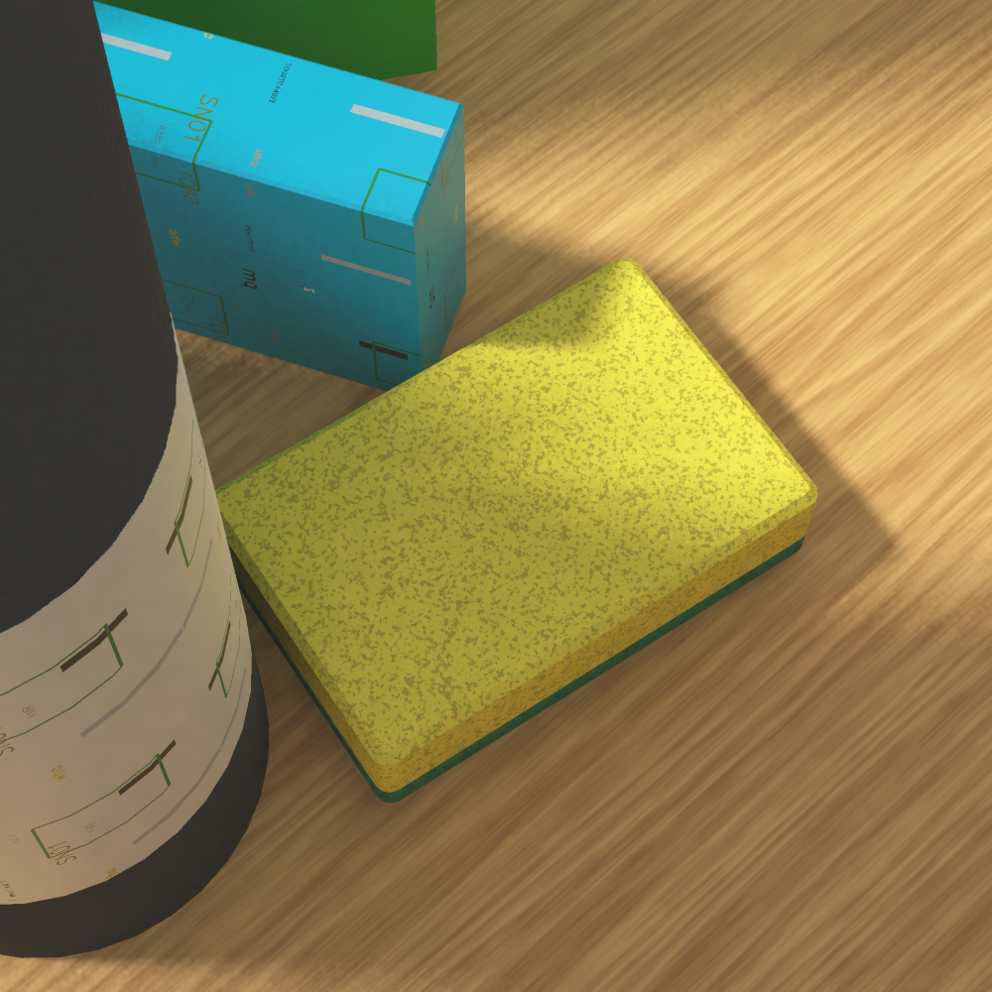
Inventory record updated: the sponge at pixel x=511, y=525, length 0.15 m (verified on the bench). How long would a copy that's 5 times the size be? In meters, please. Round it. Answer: 0.75 m
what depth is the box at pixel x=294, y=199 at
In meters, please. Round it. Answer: 0.6 m
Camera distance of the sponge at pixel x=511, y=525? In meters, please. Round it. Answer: 0.62 m
